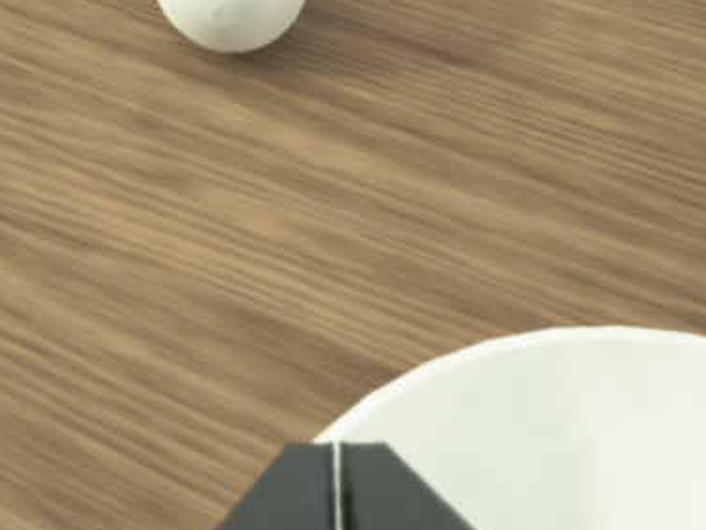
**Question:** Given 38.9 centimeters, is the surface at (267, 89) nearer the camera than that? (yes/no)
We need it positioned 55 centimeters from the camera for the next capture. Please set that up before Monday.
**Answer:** yes

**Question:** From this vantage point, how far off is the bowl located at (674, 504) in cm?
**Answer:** 18.8 centimeters

